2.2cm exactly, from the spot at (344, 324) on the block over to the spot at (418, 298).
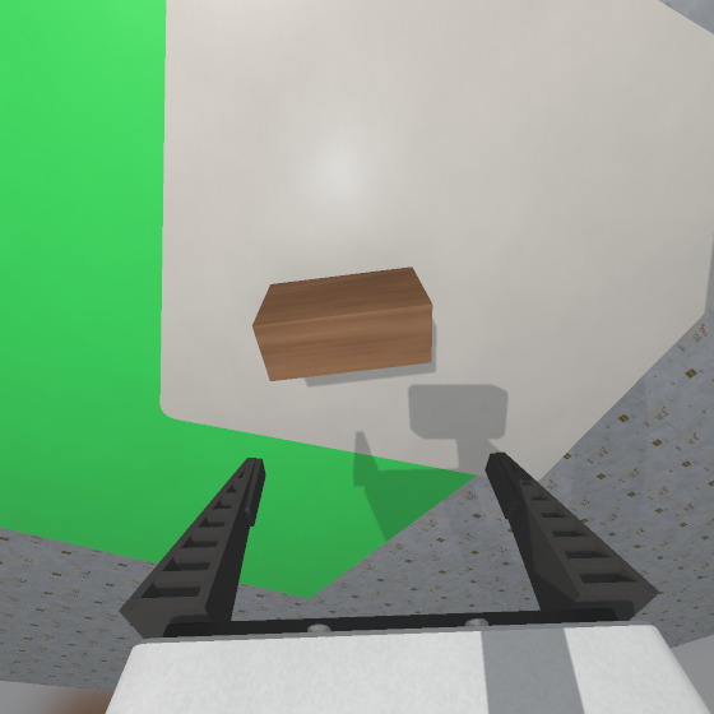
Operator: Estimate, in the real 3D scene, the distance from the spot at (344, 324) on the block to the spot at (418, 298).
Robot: 2.2cm.
